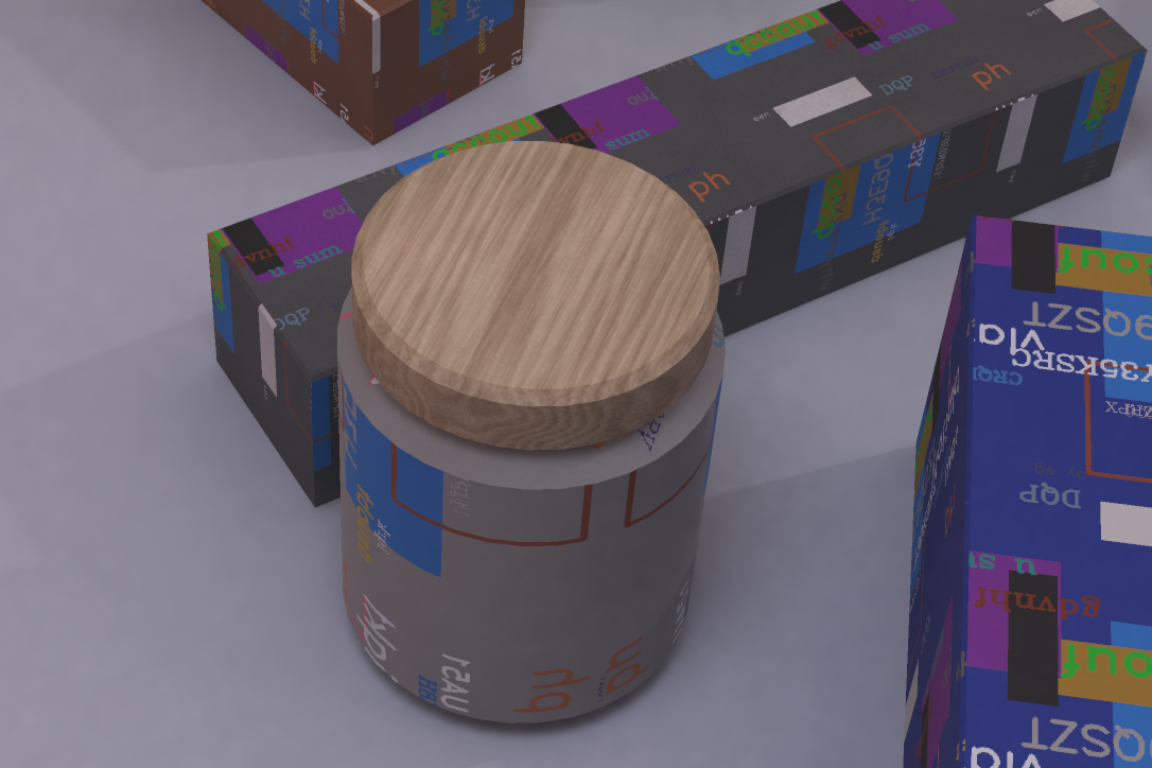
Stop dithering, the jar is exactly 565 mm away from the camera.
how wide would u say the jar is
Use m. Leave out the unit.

0.089

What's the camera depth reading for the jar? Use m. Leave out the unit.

0.565

